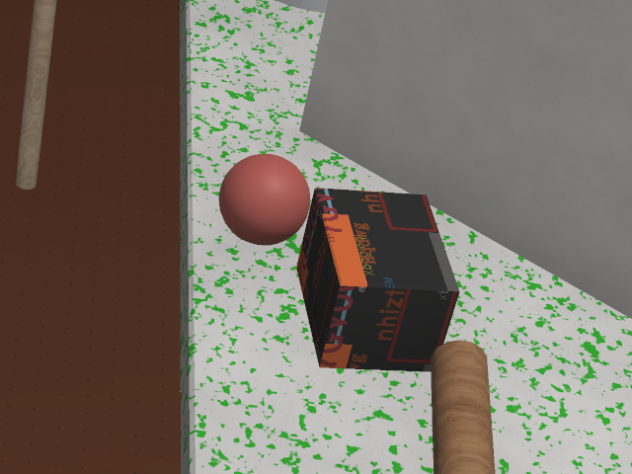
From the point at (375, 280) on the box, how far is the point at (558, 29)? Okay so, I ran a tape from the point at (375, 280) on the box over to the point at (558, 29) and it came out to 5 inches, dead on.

5 inches

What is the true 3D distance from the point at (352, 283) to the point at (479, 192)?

5 inches

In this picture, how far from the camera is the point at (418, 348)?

24 inches

